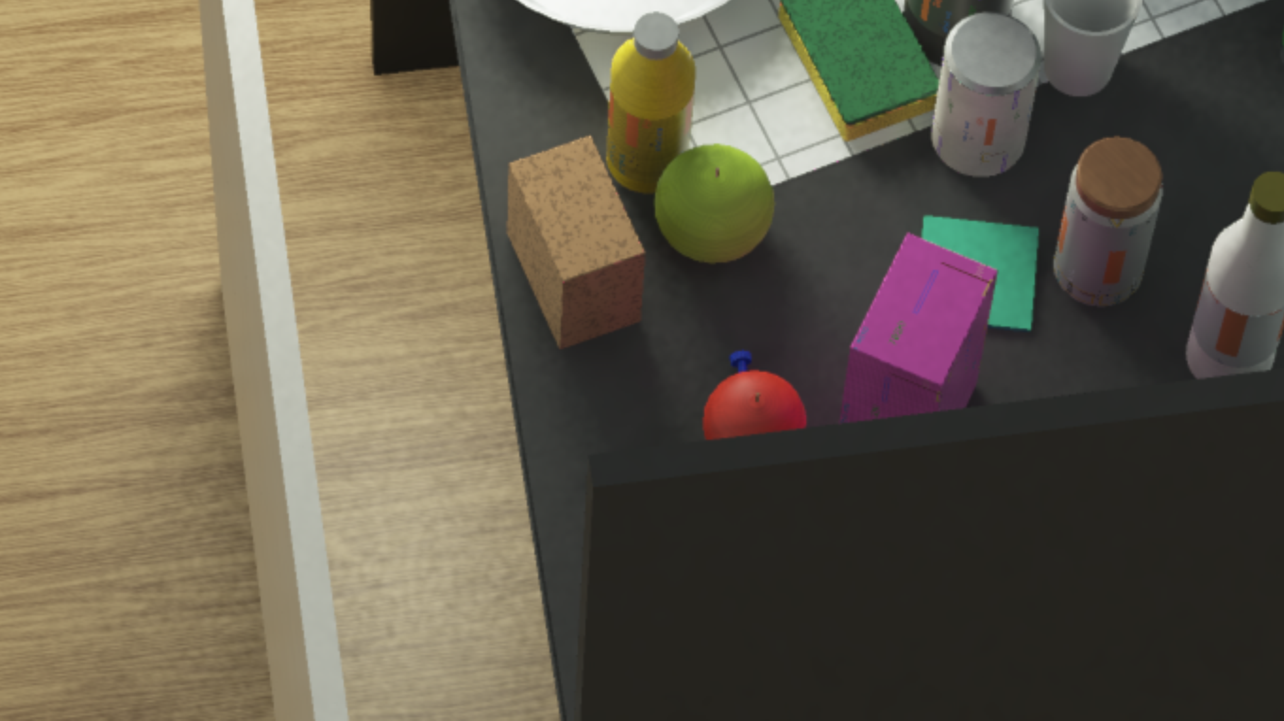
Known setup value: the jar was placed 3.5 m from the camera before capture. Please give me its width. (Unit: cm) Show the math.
Depth = 350.0 cm, as given
Endpoints: (1065, 211), (1153, 232)
Apparent size = √((1153 − 1065)² + (232 − 211)²) = 90 px
Focal length ≈ 5200 px
True size = depth × apparent size / focal length = 350.0 × 90 / 5200 = 6.1 cm
